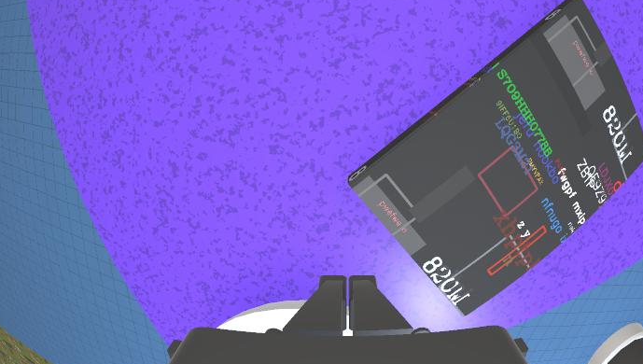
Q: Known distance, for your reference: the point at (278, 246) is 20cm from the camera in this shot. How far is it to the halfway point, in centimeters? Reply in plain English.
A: Going by the figure you gave, it's 10 cm.
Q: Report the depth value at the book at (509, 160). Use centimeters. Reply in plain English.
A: The z-distance from the camera to the book at (509, 160) is 15.8 cm.
